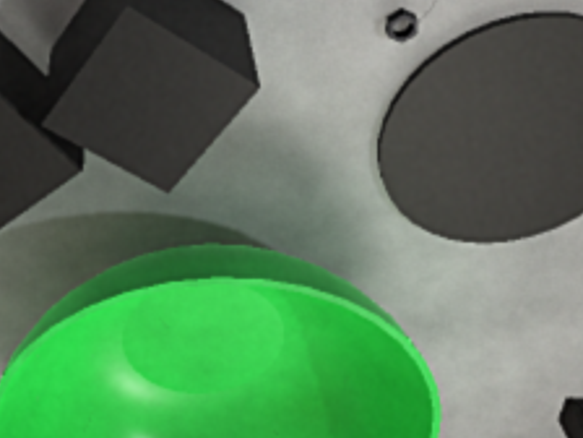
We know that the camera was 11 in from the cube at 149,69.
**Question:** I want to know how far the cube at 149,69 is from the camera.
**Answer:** 11 in.

